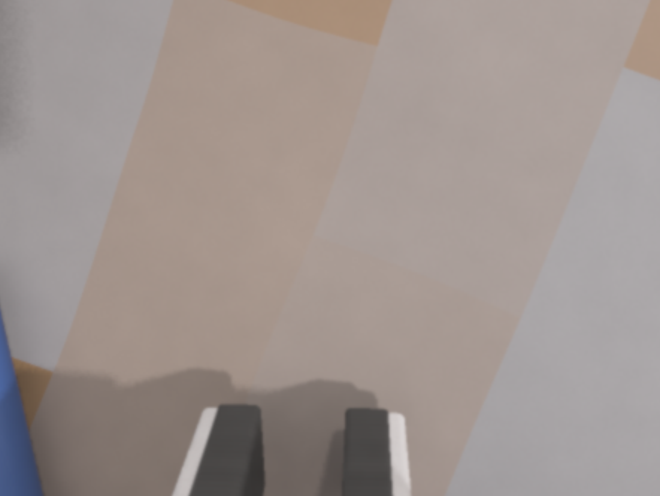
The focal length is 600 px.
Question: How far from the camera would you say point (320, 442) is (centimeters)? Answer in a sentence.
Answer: Point (320, 442) sits about 13.5 centimetres away.

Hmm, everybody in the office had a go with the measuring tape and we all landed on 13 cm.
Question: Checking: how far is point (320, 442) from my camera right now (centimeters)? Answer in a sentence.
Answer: The camera is 13 centimetres from point (320, 442).

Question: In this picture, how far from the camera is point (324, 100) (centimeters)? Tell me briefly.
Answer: 13 centimetres.

